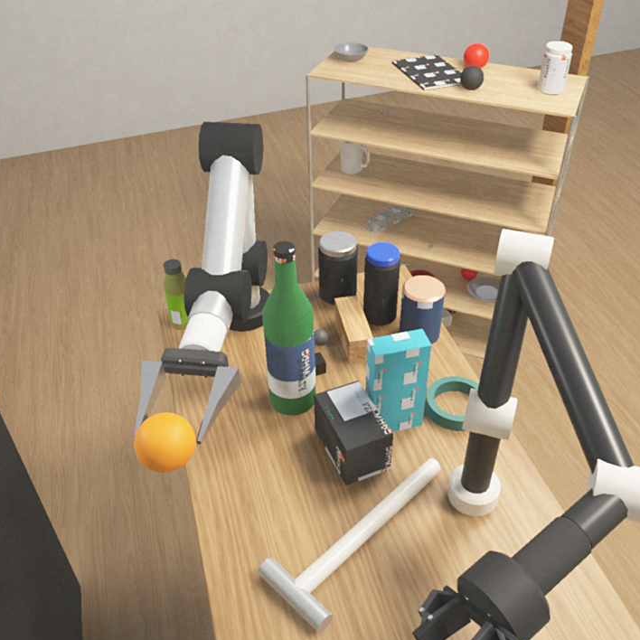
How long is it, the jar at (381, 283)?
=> 6.1 in.
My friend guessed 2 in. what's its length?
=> 6.1 in.
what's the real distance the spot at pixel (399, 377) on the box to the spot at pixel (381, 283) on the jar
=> 9.9 in.
